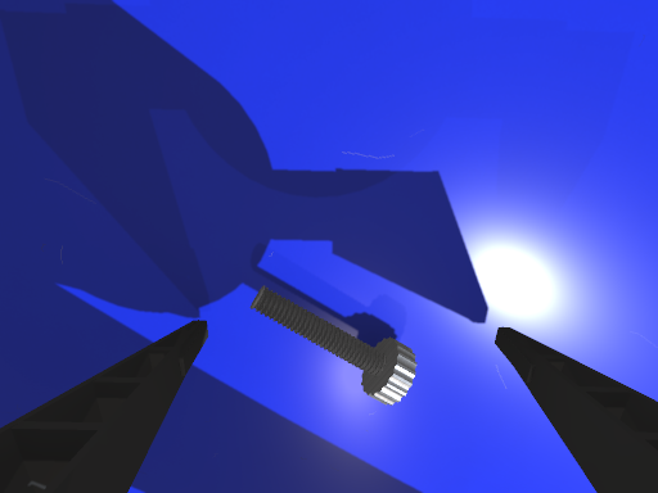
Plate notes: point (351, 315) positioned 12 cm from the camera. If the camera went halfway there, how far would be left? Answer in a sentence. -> That comes to 6 cm.
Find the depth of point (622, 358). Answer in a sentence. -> The camera is 12.8 cm from point (622, 358).
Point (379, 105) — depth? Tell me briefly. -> 9.6 cm.
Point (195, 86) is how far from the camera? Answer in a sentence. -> The depth is 9.4 cm.
